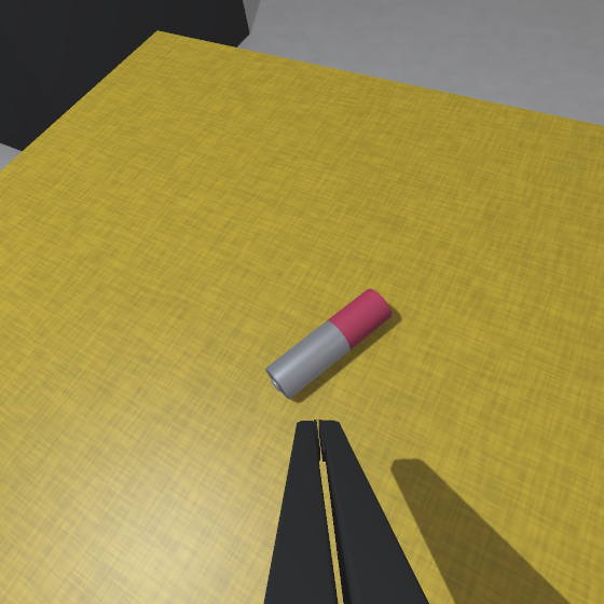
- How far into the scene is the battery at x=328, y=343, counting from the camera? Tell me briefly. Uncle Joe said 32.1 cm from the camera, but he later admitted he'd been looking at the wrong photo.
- 21 cm from the camera.
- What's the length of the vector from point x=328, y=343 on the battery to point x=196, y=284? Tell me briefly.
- 9.2 cm or so.
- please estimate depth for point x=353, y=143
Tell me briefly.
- Close to 30.1 cm.
